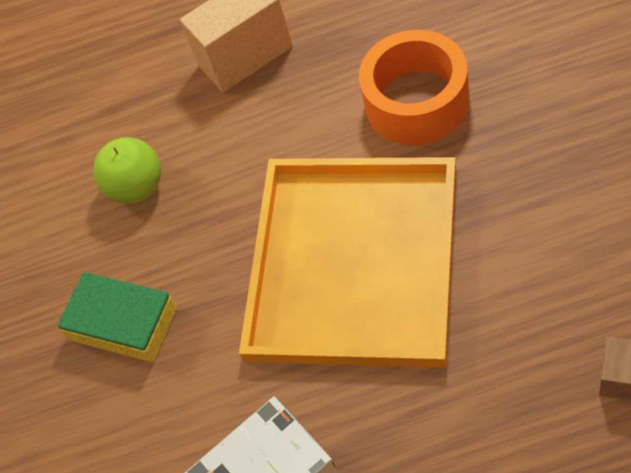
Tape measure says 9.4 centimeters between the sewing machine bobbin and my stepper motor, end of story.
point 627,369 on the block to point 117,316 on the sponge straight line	43.9 centimeters
